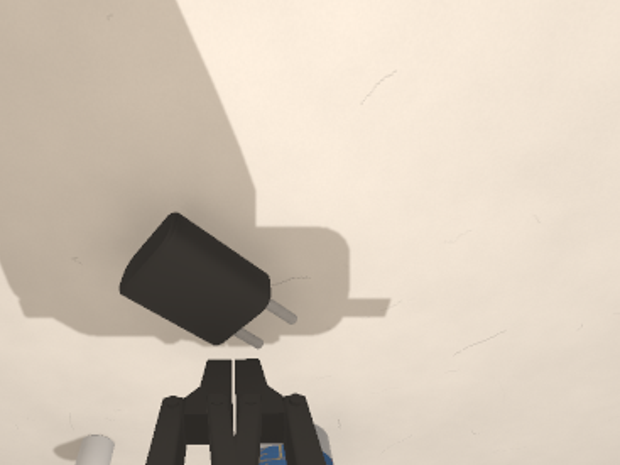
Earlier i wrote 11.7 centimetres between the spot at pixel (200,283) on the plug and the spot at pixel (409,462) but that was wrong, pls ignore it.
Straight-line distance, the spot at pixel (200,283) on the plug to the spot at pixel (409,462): 20.4 centimetres.
